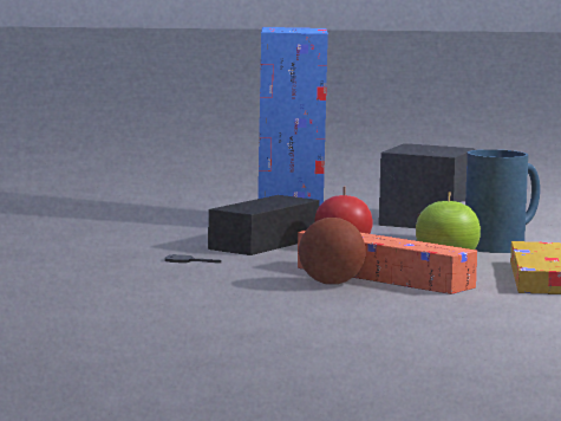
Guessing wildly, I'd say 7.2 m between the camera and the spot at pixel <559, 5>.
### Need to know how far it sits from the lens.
5.63 m

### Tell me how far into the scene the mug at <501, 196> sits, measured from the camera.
2.15 m

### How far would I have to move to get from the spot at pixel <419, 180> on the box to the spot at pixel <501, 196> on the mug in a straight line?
0.17 m

